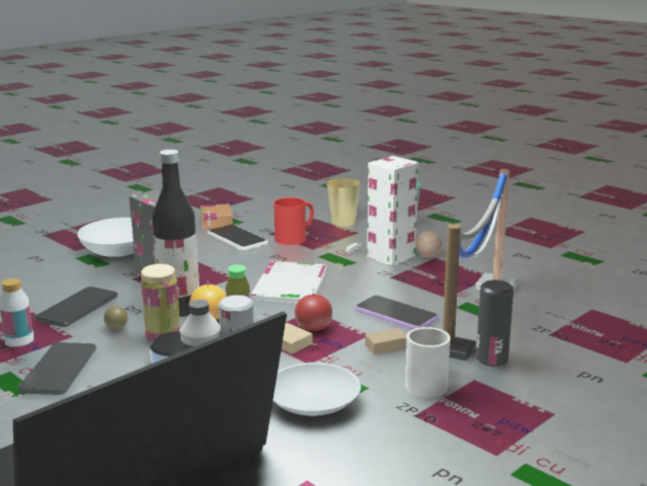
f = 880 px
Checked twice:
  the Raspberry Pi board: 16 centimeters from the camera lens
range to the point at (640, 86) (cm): 365.4
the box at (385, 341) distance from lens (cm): 147.6
